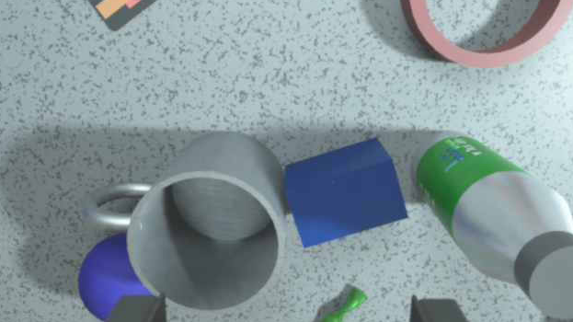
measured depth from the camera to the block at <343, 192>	0.268 meters
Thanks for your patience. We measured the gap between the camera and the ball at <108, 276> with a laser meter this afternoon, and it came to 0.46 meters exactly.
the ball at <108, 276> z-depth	0.46 meters
